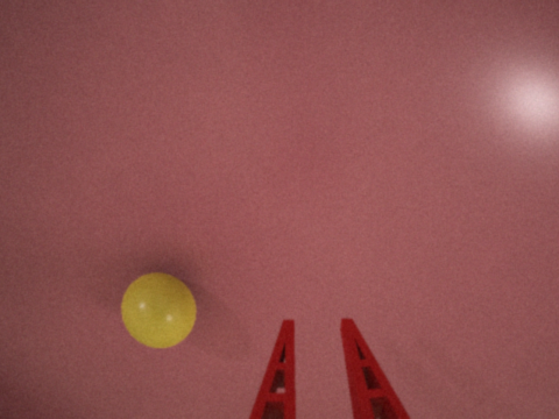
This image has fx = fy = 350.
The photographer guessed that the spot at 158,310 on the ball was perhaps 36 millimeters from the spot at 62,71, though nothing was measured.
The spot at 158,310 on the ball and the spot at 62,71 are 136 millimeters apart.
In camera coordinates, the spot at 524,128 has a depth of 150 millimeters.
